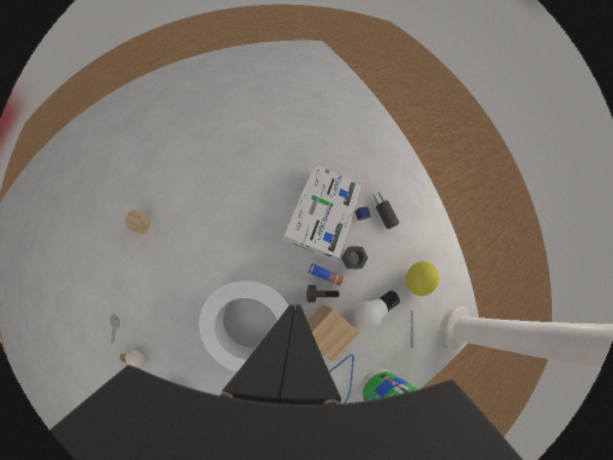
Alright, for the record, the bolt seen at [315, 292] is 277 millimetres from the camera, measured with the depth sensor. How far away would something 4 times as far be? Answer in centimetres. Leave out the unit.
110.8
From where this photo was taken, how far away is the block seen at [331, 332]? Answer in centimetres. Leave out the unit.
23.9
